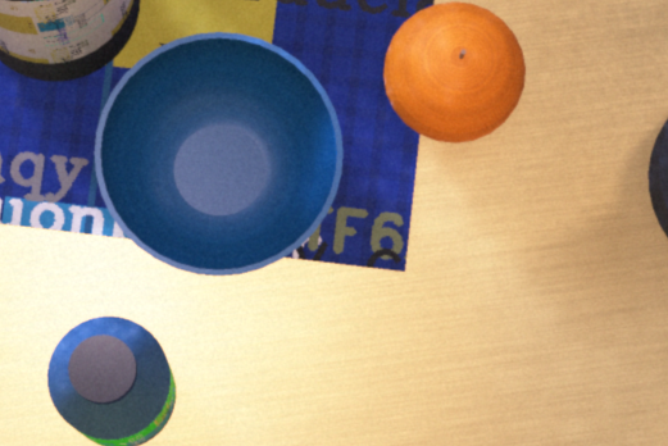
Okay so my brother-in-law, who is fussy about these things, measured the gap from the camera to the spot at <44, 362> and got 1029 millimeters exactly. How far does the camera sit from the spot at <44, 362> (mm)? 1029 millimeters.
